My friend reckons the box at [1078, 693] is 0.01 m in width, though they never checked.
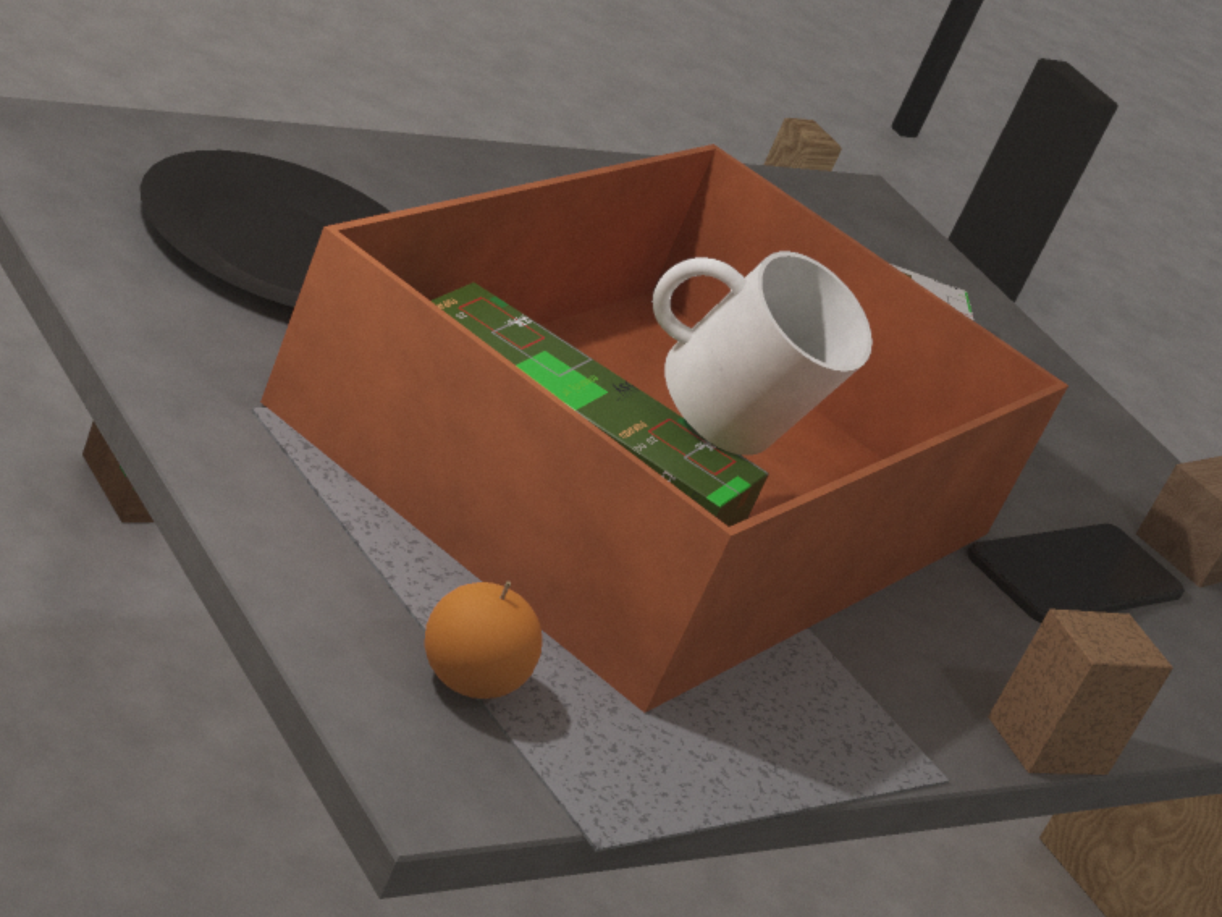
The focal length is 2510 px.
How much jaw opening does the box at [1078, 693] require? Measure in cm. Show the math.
Depth ≈ 143.6 cm
Edges: (1021, 659), (1135, 727)
Span in the image = sqrt((1135 - 1021)^2 + (727 - 659)^2) = 133 px
True span = depth * span in the image / focal length = 143.6 * 133 / 2510 = 7.6 cm
